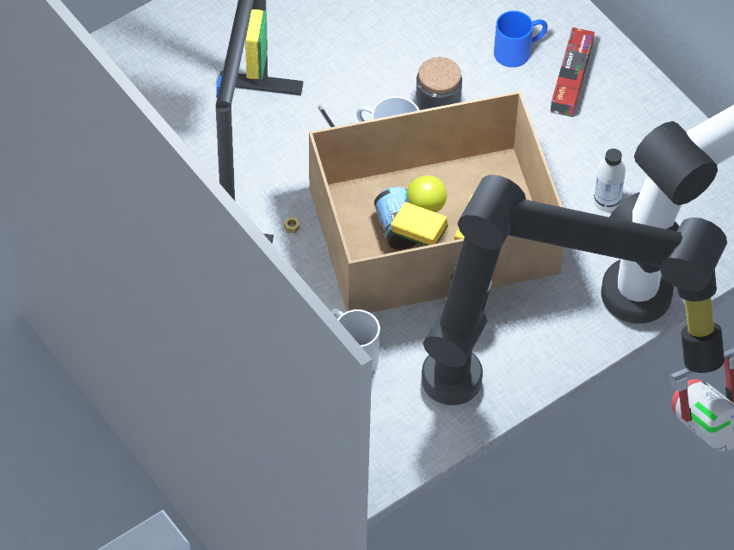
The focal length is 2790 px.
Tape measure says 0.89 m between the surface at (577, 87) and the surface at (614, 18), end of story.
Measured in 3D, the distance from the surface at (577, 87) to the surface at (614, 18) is 0.89 m.
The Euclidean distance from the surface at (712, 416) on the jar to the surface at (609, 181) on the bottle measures 0.48 m.
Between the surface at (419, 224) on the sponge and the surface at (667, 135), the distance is 0.38 m.
